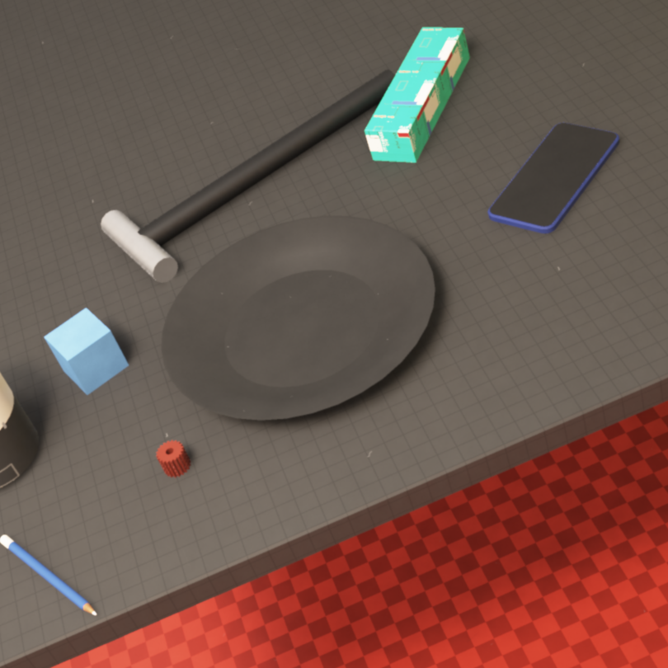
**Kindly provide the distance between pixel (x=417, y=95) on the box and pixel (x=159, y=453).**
approx 461 mm

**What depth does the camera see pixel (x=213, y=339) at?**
1181 mm.

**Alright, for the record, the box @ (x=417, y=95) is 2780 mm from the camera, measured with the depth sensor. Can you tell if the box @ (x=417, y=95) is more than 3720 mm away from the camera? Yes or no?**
No.

